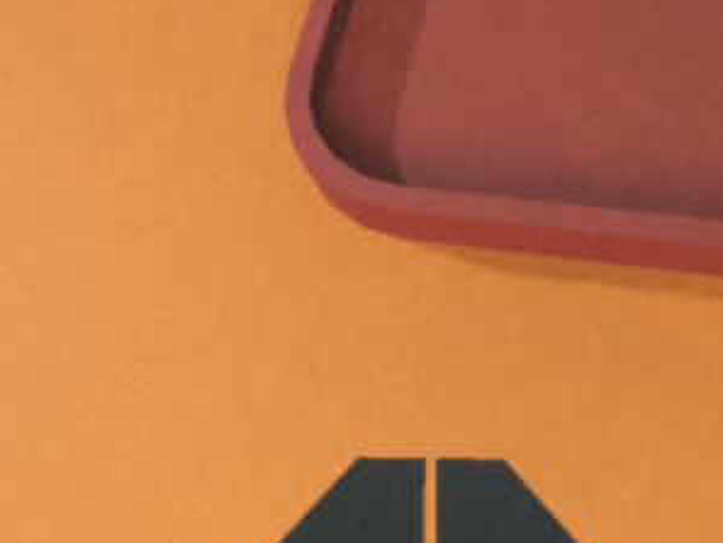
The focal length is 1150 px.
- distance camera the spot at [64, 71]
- 11.8 in
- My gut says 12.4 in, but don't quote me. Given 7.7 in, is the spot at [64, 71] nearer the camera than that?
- no
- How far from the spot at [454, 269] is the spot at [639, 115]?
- 2.1 in
